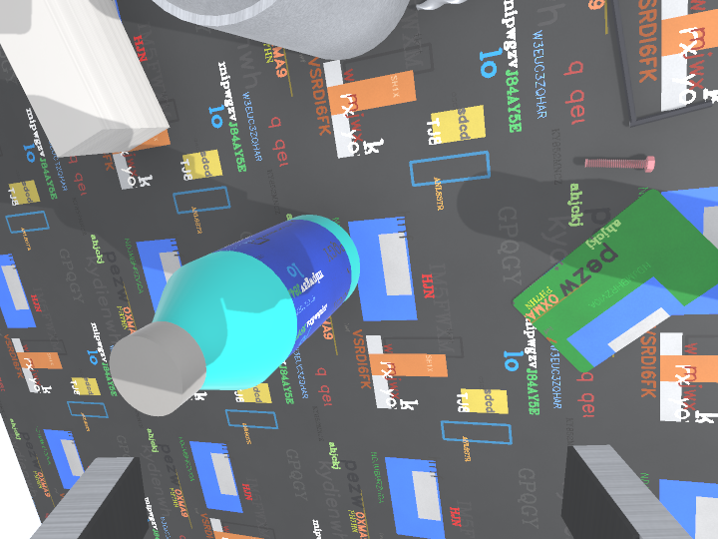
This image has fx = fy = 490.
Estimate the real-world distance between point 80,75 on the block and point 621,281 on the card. approximately 29cm
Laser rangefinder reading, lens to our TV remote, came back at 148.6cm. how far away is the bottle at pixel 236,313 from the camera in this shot approximately 18.4cm
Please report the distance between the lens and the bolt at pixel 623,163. approximately 22.3cm
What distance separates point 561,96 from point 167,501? approximately 40.5cm
